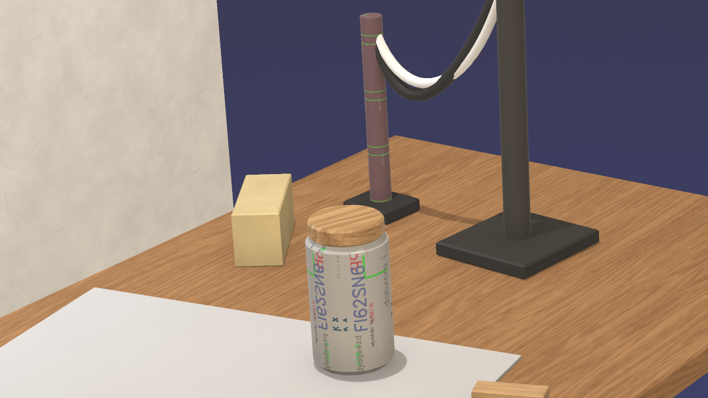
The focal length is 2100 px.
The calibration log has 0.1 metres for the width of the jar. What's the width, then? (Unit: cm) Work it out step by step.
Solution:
Real size = 10.0 cm (as stated)
There's nothing to calculate: the width is 10.0 cm.
